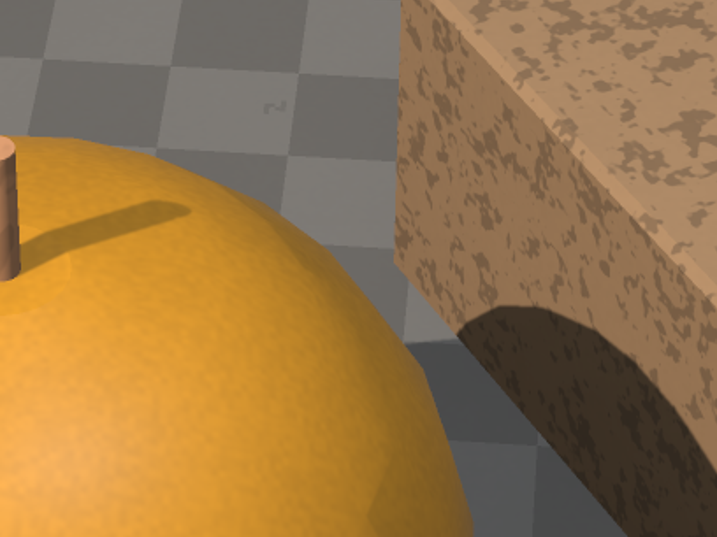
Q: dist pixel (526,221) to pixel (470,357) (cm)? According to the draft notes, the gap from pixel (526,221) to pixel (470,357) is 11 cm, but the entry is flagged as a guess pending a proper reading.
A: Approximately 2.2 cm
